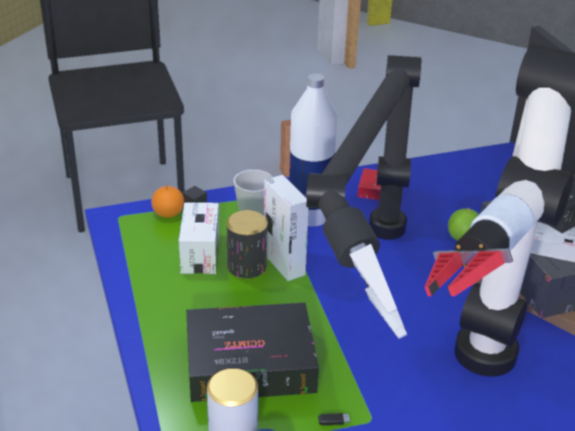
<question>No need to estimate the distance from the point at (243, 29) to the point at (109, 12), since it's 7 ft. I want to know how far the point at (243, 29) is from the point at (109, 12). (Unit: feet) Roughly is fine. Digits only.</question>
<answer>7</answer>
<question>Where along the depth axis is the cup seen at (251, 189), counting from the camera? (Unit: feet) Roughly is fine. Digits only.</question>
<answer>8</answer>
